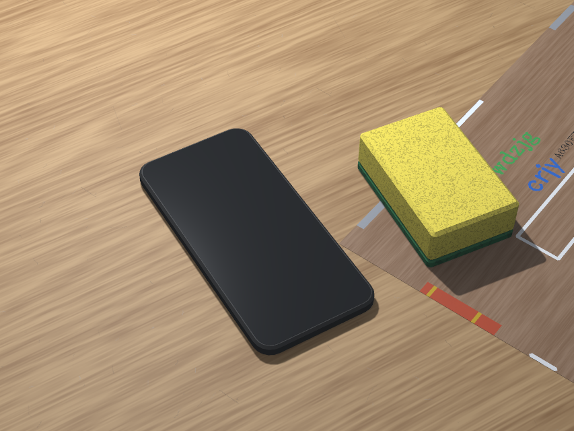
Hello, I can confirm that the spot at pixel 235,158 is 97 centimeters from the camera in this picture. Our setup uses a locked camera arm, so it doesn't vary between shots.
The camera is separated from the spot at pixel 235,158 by 97 centimeters.
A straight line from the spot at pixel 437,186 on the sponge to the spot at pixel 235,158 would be 16 centimeters long.
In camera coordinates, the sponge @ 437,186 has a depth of 92 centimeters.
